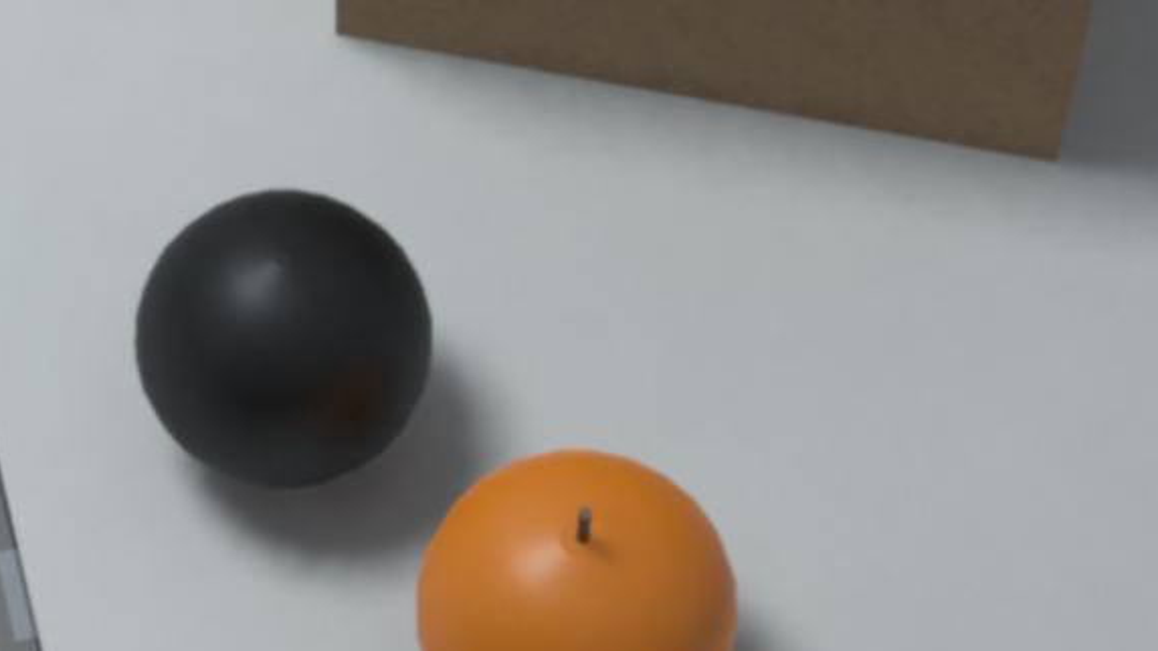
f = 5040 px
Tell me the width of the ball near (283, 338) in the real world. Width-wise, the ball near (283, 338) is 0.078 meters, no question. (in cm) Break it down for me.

Physical size = 7.8 cm (given)
Answer: 7.8 cm
